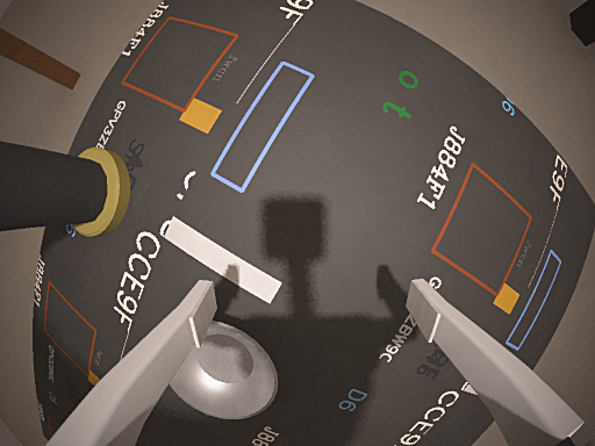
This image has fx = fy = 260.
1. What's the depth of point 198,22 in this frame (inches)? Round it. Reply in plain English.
Point 198,22 is at a depth of 8 inches.
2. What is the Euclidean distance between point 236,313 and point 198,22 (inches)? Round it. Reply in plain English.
The segment joining point 236,313 and point 198,22 has a length of 12 inches.
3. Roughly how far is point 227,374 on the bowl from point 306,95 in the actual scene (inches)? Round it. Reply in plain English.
The straight-line distance between point 227,374 on the bowl and point 306,95 is 11 inches.
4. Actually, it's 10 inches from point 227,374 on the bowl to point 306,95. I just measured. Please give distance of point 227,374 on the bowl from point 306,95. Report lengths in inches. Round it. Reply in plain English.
In the real scene, point 227,374 on the bowl and point 306,95 are separated by 10 inches, point to point.
